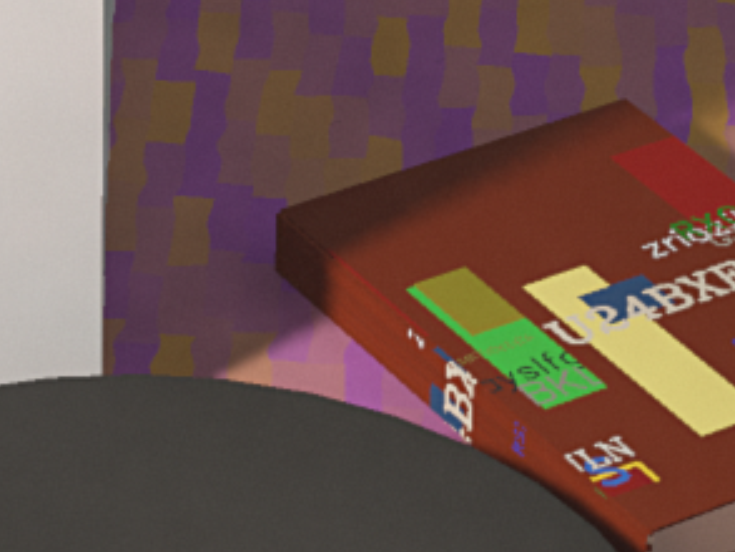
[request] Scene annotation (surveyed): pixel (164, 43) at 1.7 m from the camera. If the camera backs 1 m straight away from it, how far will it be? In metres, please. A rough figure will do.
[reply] 2.7 m
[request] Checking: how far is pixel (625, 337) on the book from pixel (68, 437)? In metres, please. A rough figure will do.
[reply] 0.2 m
